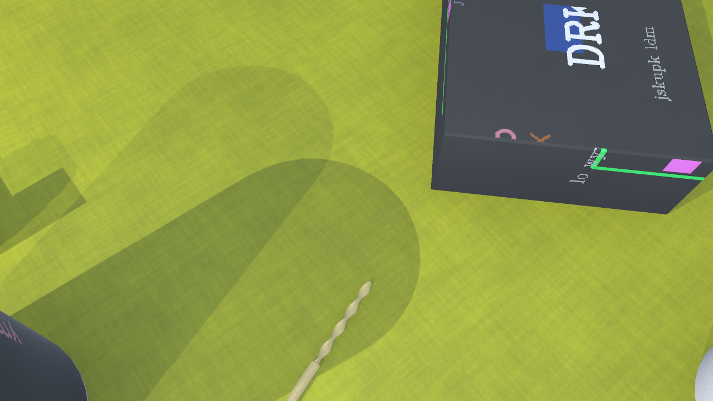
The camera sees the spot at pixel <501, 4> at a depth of 21.4 centimetres.
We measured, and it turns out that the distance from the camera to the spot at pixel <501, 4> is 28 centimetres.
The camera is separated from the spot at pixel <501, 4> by 28 centimetres.
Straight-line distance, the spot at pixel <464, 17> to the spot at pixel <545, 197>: 9.6 centimetres.
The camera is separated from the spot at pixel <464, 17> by 27.5 centimetres.
